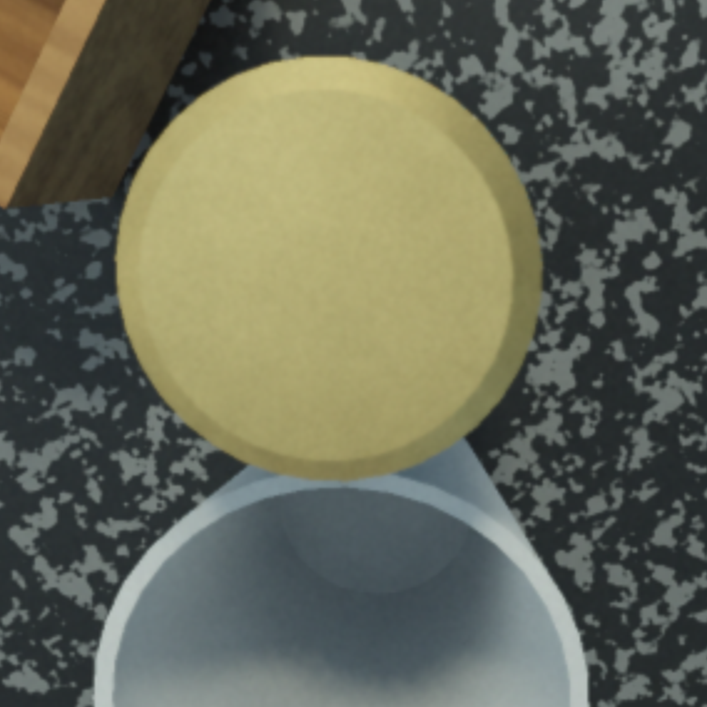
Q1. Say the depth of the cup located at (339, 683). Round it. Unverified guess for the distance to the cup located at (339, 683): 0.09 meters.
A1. 0.23 meters

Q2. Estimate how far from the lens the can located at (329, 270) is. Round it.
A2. 0.12 meters

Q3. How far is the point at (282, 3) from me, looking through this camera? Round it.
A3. 0.24 meters

